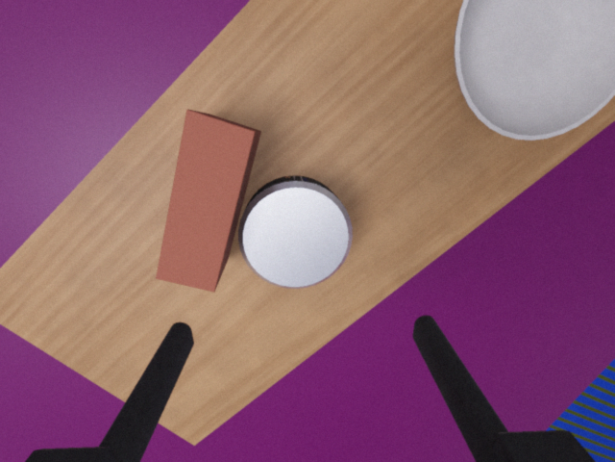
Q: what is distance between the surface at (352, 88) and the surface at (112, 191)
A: 198 millimeters
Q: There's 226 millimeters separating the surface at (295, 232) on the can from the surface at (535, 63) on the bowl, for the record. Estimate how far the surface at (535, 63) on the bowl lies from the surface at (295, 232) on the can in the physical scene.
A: 226 millimeters
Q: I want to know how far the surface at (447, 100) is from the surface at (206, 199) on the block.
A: 200 millimeters
